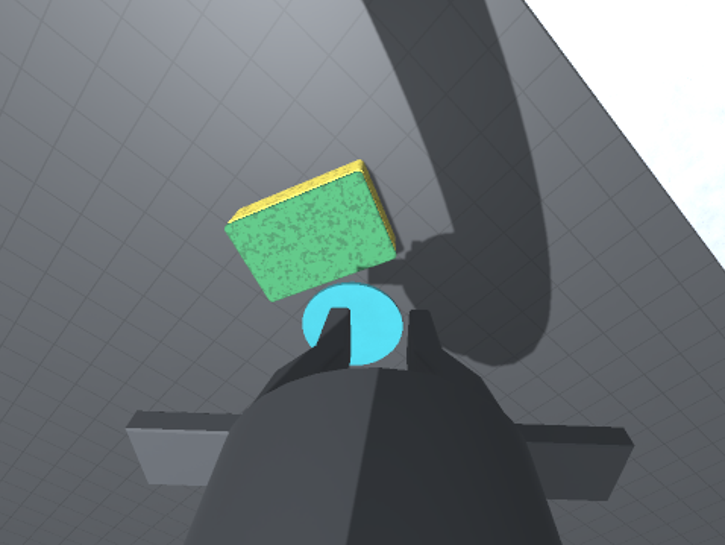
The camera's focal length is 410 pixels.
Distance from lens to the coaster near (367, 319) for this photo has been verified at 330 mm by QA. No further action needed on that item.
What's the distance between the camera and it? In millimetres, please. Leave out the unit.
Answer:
330
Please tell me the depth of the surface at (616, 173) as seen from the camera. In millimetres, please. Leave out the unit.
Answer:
271
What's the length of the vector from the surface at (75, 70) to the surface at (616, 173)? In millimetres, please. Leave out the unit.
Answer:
344
